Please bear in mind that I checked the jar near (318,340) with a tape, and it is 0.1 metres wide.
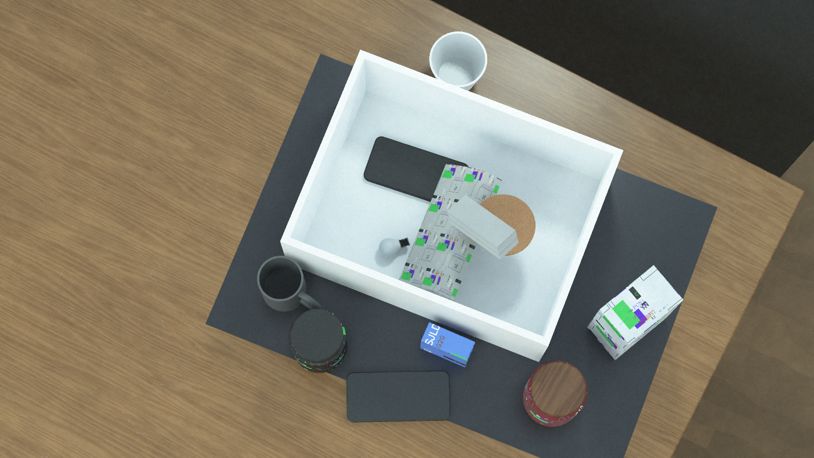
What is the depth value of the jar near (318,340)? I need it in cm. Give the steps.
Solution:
Actual size = 10.0 cm (as stated)
Endpoints: (291, 349), (344, 332)
Size in the image = sqrt((344 - 291)^2 + (349 - 332)^2) = 56 px
Focal length ≈ 1840 px
Depth = focal length * actual size / size in the image = 1840 * 10.0 / 56 = 328.6 cm
